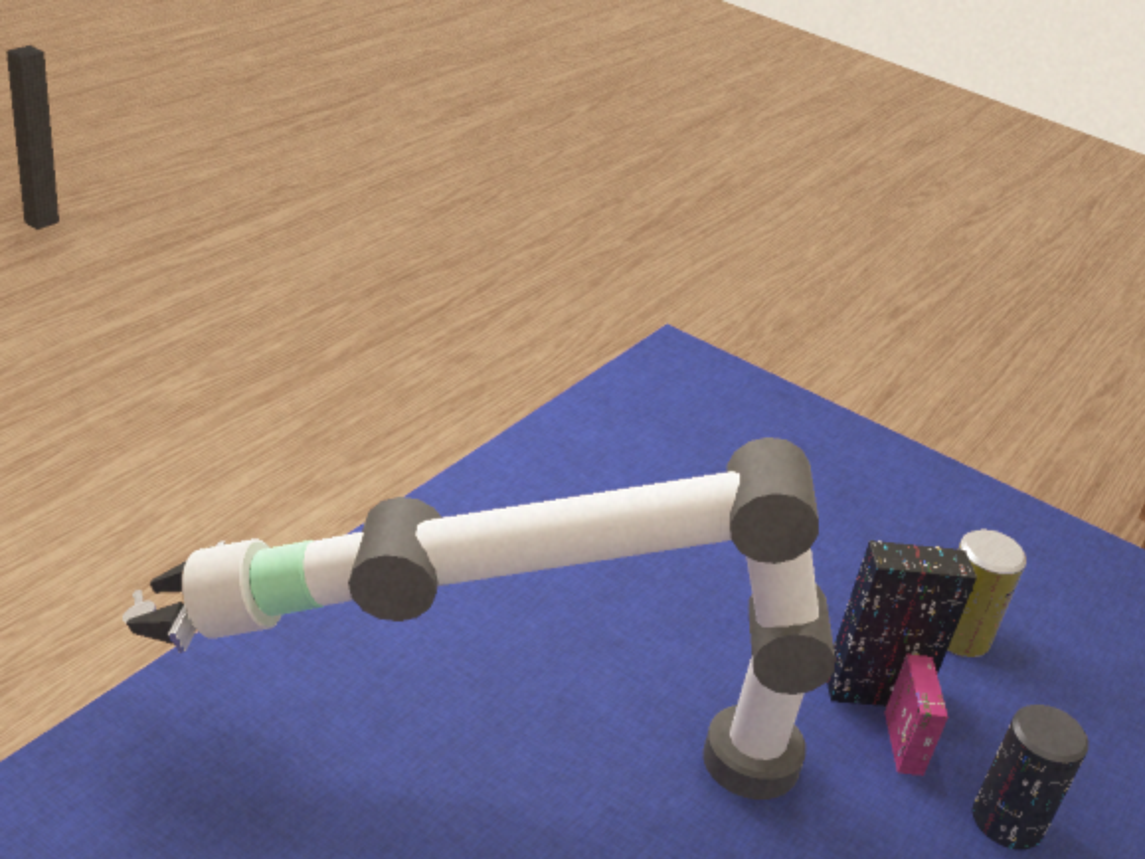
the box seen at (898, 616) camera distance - 127.9 cm
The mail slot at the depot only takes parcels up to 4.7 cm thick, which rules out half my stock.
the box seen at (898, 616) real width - 9.9 cm
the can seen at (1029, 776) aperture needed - 6.3 cm
